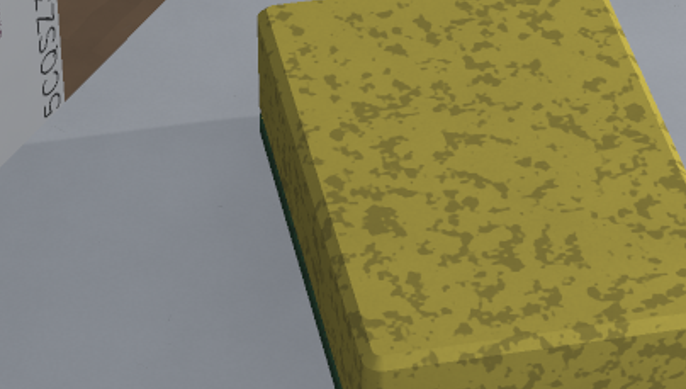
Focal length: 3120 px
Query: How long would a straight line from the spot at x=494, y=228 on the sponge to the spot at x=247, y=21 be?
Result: About 125 millimeters, straight-line.
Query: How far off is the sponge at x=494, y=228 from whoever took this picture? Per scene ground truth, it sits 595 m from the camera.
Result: Roughly 595 millimeters. The 595 m figure must have the wrong number or unit.
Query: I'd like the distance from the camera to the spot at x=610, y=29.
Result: It's 643 millimeters away.
